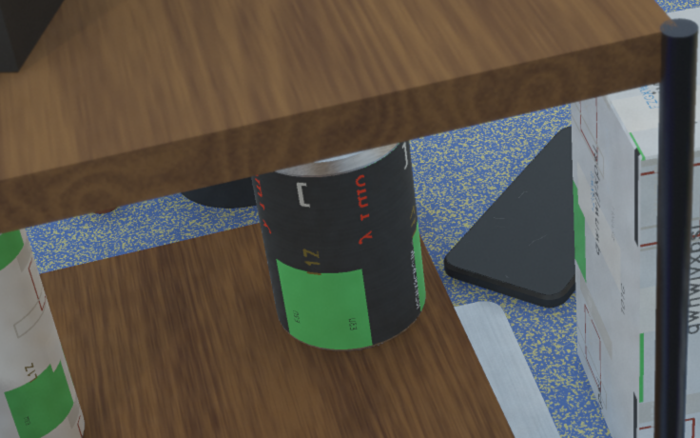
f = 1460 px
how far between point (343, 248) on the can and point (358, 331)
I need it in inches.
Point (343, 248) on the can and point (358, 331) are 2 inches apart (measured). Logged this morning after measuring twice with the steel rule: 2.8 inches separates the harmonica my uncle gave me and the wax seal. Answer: 2 inches
